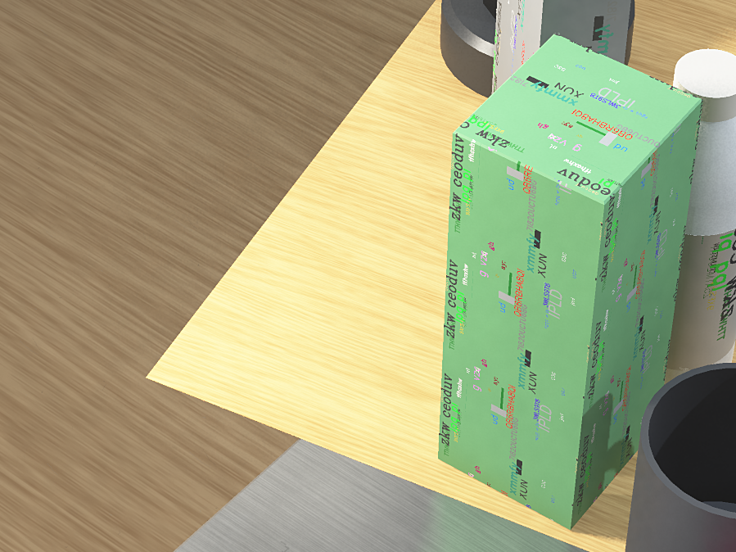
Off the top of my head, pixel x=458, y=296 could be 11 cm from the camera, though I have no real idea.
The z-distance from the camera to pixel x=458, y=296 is 102 cm.
